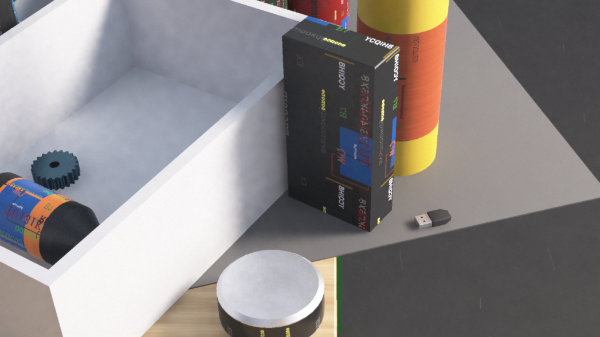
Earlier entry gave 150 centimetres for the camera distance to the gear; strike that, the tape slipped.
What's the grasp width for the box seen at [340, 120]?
9.5 centimetres
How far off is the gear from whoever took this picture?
95.2 centimetres
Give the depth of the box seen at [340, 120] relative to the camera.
83 centimetres
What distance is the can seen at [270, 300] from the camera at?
79.2 centimetres
